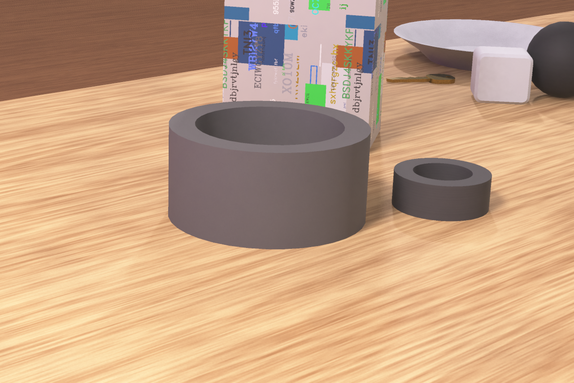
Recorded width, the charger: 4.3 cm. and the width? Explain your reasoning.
True size = 4.3 cm (given)
No estimate is needed, so the answer is 4.3 cm.
